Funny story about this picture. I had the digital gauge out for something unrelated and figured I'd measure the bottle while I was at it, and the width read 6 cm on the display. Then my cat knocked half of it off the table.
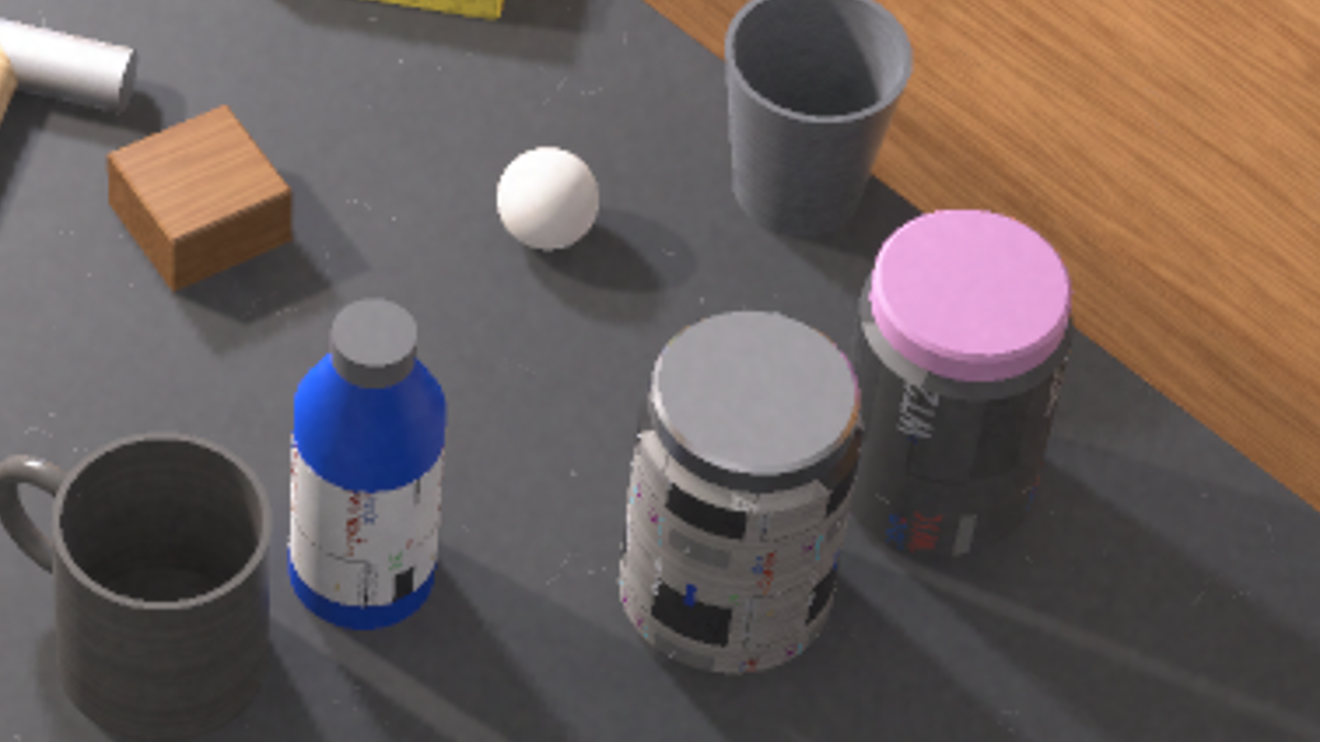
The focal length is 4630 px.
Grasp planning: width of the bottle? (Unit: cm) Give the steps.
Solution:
Actual size = 6.0 cm (from the question)
So the width is 6.0 cm.
